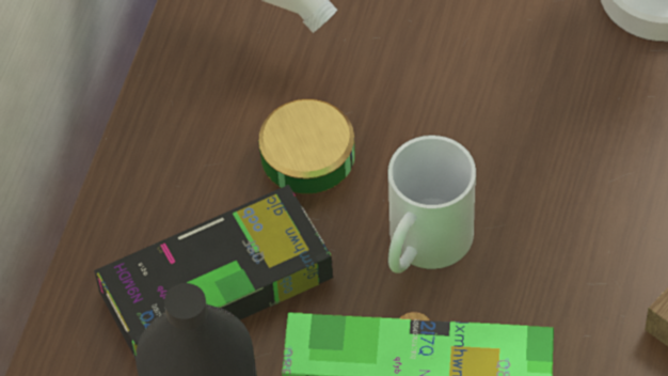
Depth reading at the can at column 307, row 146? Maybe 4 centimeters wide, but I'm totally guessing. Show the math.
Real span ≈ 8.3 cm
Opposite edges: (259, 146), (353, 146)
Span in pixels = 353 - 259 = 94 px
Focal length ≈ 2320 px
Distance from the camera = focal length · real span / span in pixels = 2320 · 8.3 / 94 = 204.9 cm
